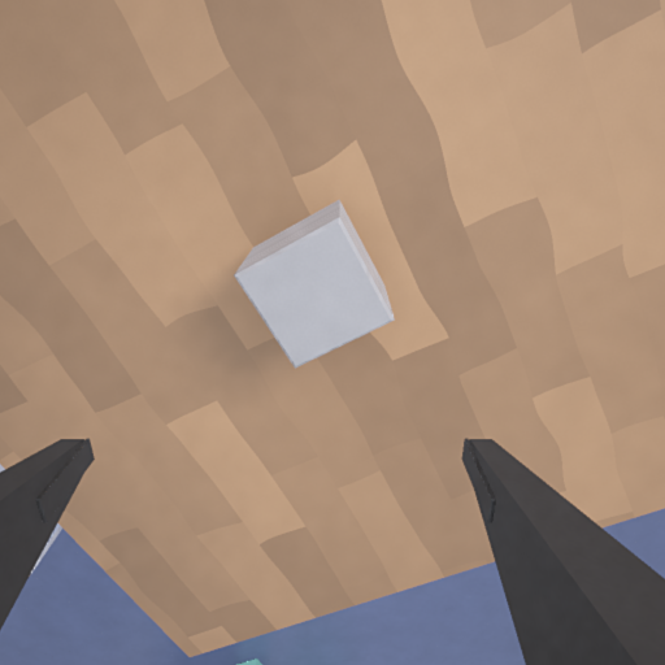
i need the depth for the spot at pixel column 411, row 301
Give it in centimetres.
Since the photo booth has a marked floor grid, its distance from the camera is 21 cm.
21cm
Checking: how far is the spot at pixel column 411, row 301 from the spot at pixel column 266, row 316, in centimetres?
7.5cm
